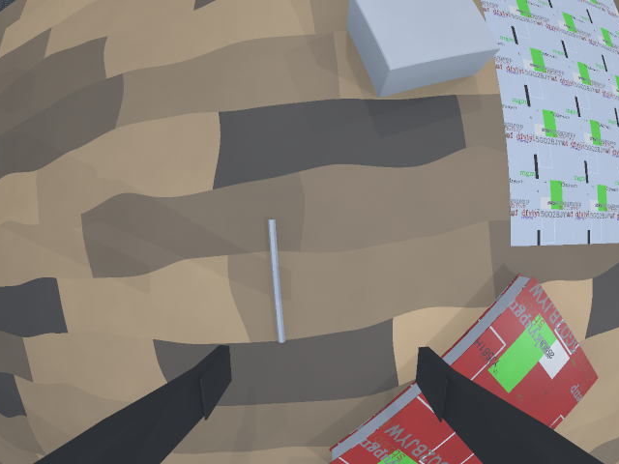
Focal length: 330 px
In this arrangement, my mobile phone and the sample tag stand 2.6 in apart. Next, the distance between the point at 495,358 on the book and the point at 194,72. Approx. 11.7 in.
